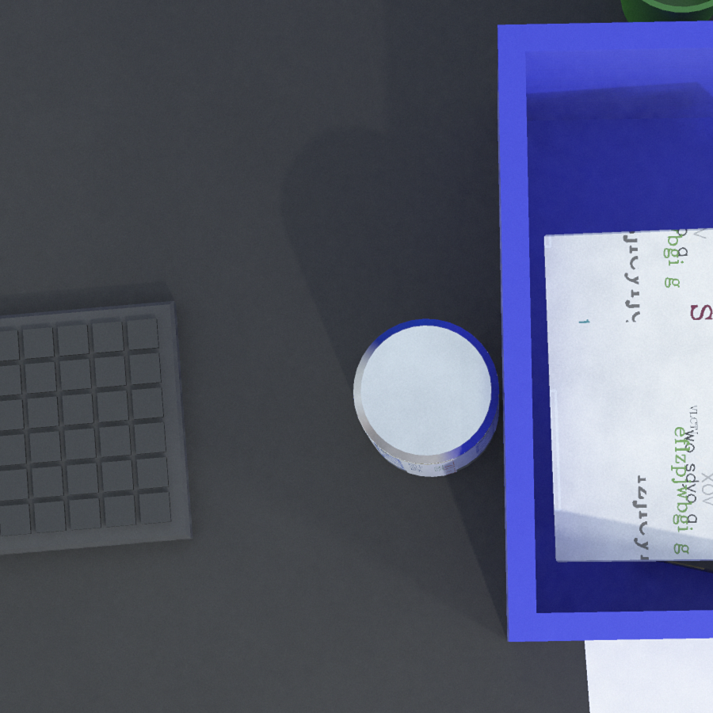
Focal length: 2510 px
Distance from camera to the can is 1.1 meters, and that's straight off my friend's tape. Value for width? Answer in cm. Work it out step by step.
Depth ≈ 110.0 cm, as given
Edge pixels: (354, 397), (498, 397)
Size in pixels = 498 − 354 = 144 px
Real size = depth × size in pixels / focal length = 110.0 × 144 / 2510 = 6.3 cm
